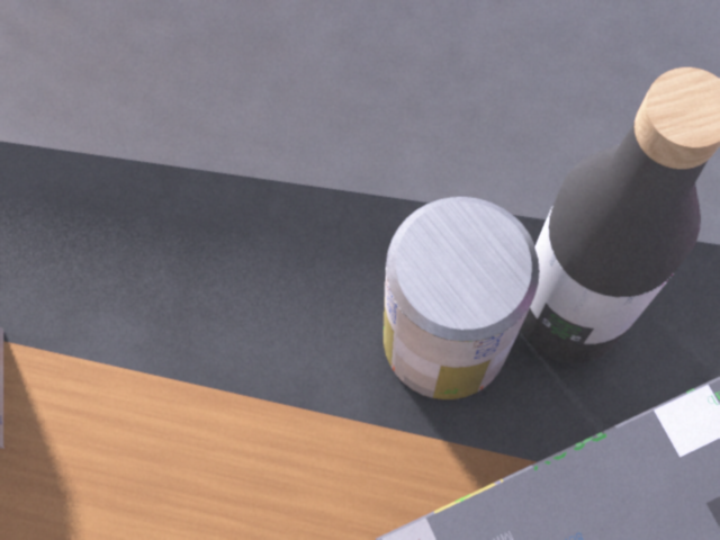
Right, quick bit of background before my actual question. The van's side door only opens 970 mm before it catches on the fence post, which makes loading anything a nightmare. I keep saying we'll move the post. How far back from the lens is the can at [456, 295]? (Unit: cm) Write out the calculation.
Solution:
Actual size ≈ 6.3 cm
Edges: (385, 295), (531, 301)
Apparent size = √((531 - 385)² + (301 - 295)²) = 146 px
Focal length ≈ 1070 px
Depth = focal length × actual size / apparent size = 1070 × 6.3 / 146 = 46.2 cm
